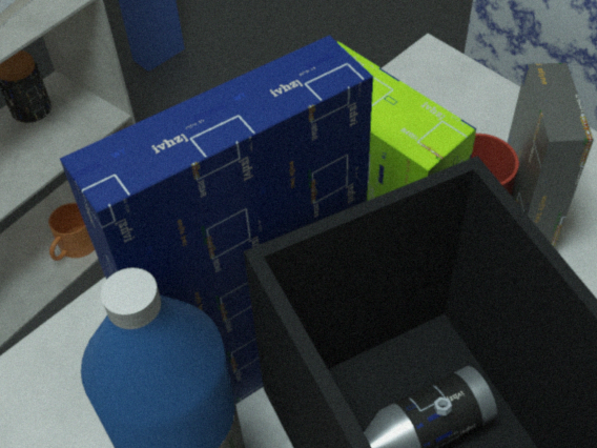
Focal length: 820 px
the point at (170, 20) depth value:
81.9 inches
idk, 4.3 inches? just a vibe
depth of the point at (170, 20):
81.9 inches
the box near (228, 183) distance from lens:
20.9 inches
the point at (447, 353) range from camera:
30.5 inches
